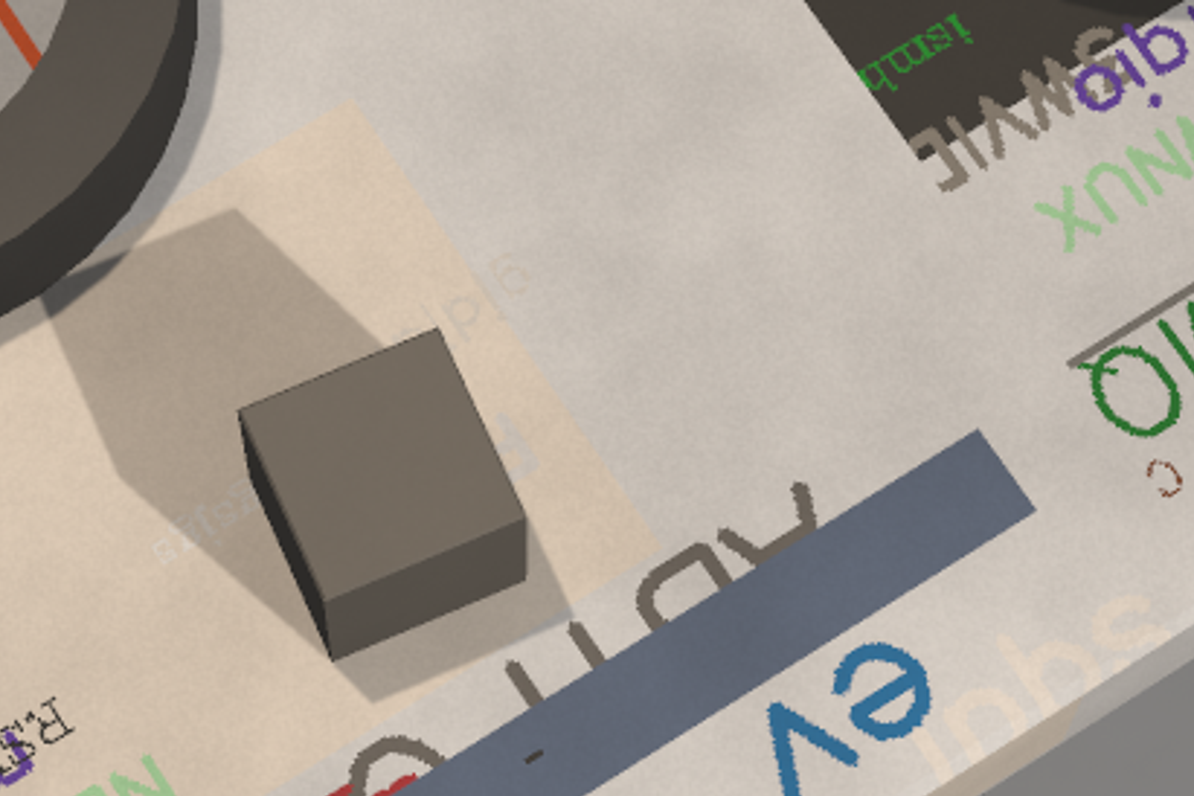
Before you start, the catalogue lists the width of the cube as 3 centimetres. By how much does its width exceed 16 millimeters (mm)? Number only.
14

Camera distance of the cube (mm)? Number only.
561

